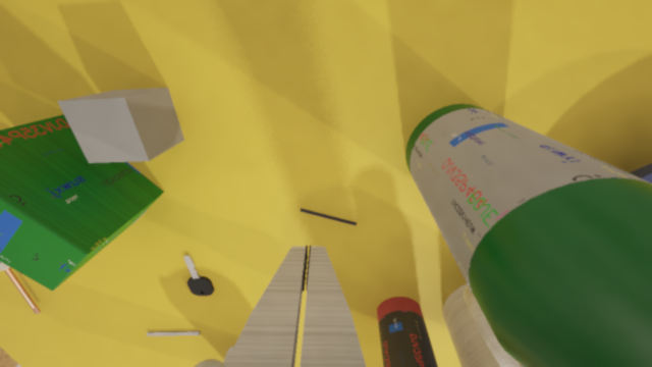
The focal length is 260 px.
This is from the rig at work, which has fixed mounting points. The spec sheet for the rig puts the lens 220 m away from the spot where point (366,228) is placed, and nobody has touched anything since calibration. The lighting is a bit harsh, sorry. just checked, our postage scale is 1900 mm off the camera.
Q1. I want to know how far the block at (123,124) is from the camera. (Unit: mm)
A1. About 148 mm

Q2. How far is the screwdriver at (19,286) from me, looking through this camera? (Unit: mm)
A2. About 268 mm

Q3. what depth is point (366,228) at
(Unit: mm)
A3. 220 m can't be right. It looks like about 220 mm.

